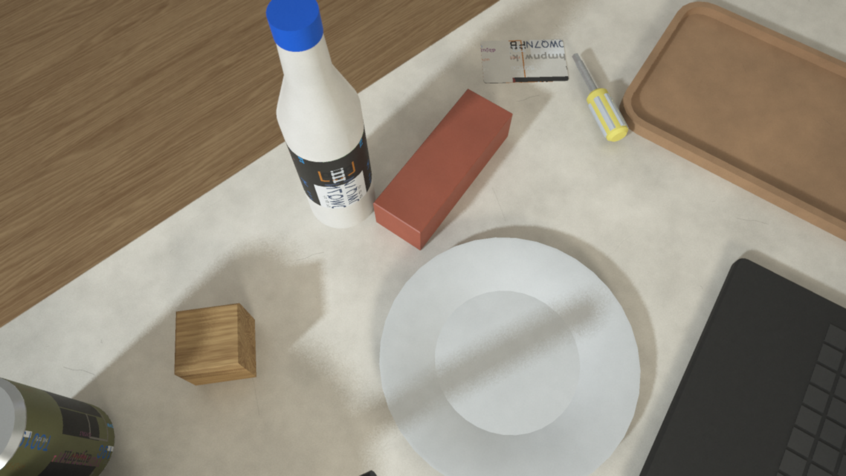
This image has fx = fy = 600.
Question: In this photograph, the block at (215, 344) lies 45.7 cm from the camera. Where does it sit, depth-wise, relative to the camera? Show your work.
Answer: Distance from the camera = 45.7 cm (given)
There's nothing to calculate: the depth is 45.7 cm.
